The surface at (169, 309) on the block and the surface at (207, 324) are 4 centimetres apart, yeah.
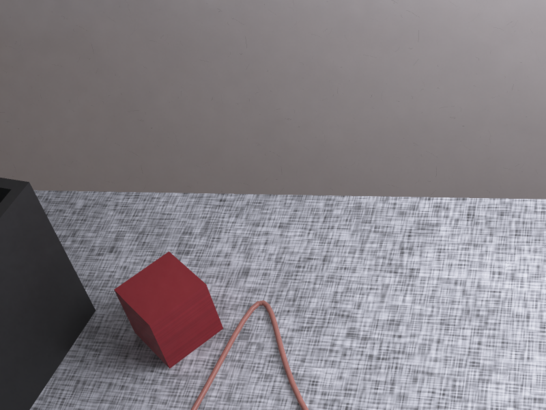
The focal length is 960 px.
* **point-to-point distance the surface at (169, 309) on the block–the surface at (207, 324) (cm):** 4
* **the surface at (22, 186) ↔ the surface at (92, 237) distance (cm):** 16
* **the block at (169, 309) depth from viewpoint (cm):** 66
